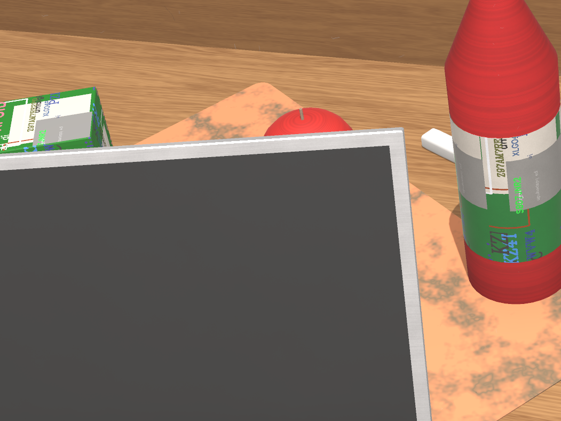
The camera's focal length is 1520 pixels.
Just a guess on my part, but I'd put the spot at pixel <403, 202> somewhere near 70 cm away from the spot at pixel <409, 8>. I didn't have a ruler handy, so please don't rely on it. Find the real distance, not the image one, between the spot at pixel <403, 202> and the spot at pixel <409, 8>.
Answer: Measured point to point, the spot at pixel <403, 202> and the spot at pixel <409, 8> are 75 cm apart.
